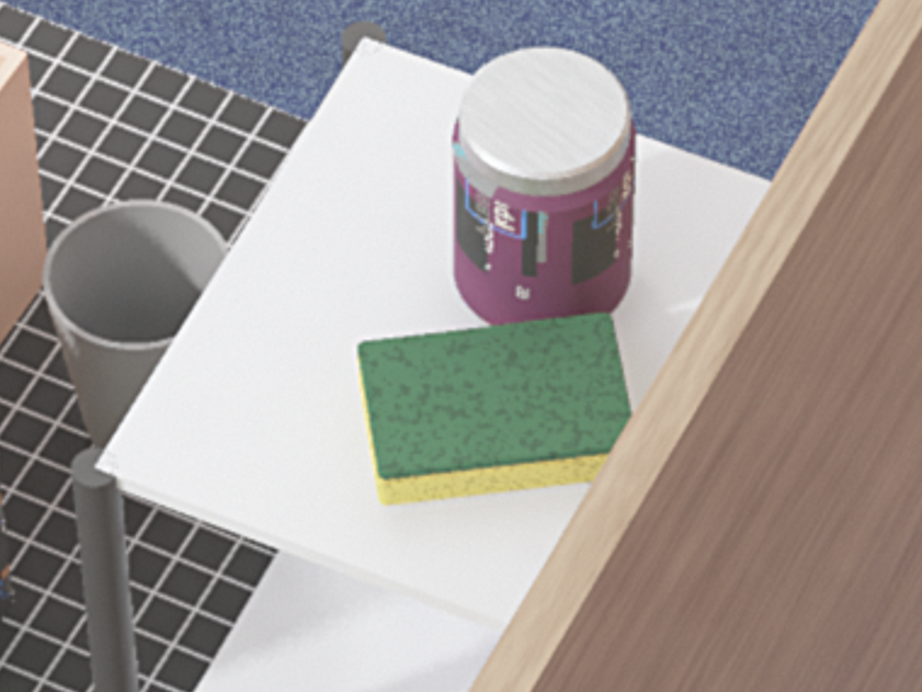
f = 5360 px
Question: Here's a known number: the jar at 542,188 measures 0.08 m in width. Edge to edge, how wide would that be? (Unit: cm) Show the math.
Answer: True span ≈ 8.0 cm (as stated)
So the width is 8.0 cm.
